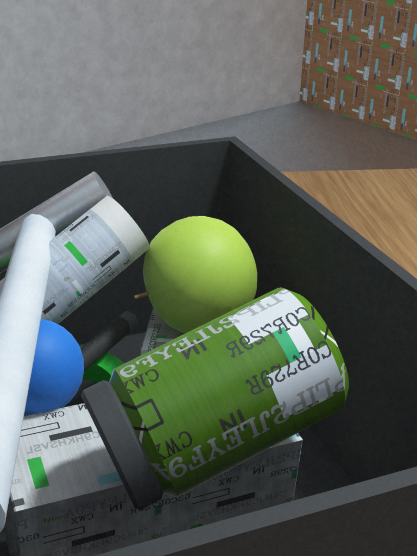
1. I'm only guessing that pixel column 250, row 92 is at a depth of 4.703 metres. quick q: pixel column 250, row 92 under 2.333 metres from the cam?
no
